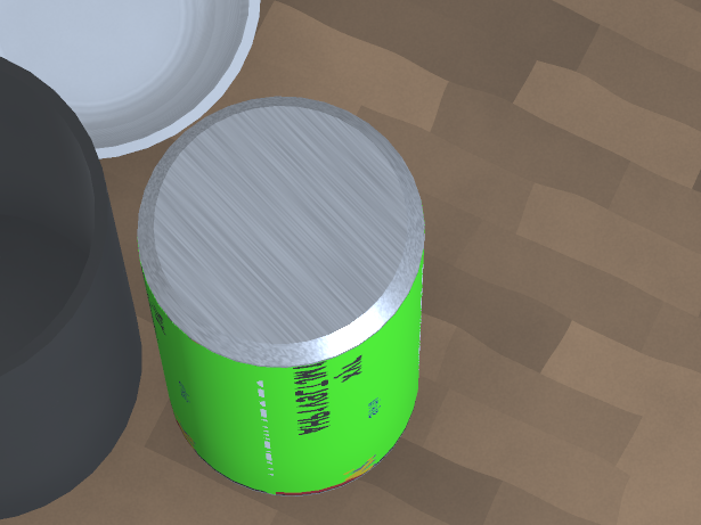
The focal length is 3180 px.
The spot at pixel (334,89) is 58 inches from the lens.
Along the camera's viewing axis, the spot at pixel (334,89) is 58 inches out.
